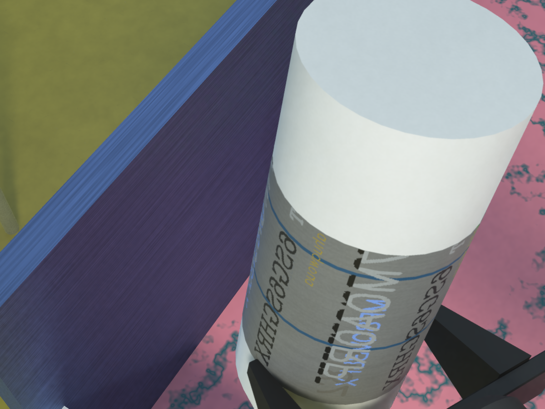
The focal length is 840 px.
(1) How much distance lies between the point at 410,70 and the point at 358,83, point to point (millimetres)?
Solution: 15 mm
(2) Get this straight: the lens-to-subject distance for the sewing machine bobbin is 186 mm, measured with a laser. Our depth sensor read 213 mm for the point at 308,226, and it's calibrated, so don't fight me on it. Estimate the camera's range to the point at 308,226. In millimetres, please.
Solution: 213 mm
